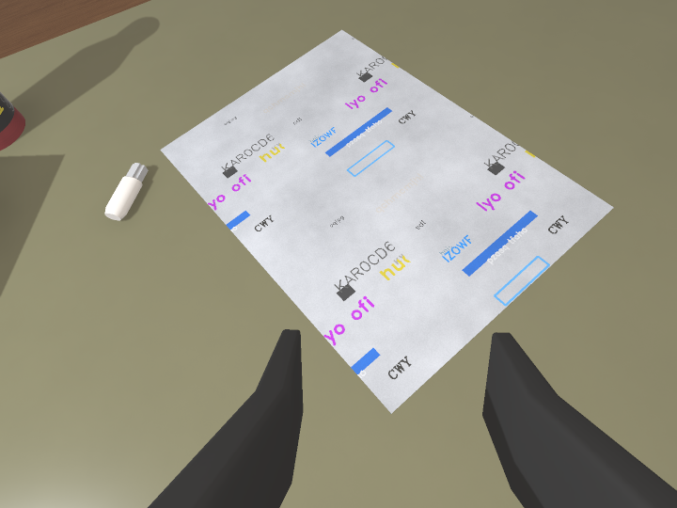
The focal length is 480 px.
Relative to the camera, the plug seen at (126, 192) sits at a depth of 383 millimetres.
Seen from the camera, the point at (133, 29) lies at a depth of 512 millimetres.
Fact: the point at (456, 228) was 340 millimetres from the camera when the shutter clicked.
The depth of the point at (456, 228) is 340 millimetres.
